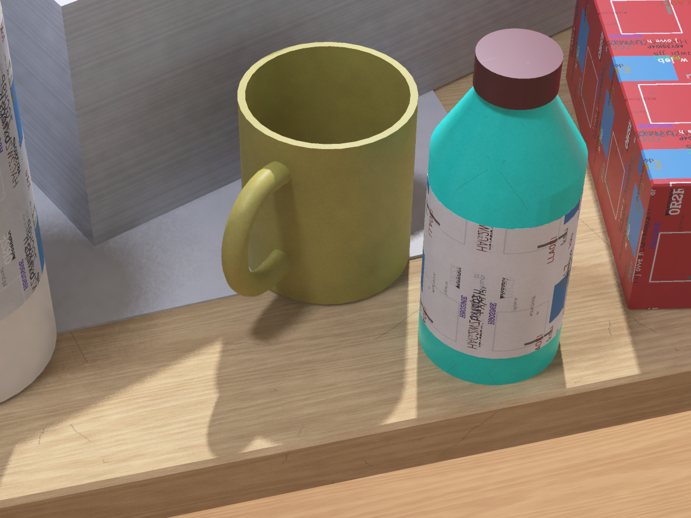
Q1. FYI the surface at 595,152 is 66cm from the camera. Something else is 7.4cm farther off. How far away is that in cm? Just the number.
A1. 73.4

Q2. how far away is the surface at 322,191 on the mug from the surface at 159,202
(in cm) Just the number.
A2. 10.4

